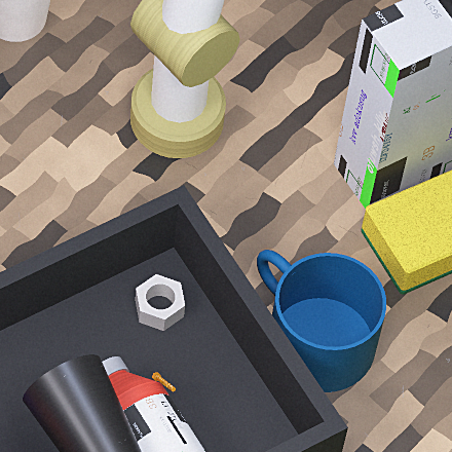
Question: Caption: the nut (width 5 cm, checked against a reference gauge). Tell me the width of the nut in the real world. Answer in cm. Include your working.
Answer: True span ≈ 5.0 cm (from the question)
So the width is 5.0 cm.
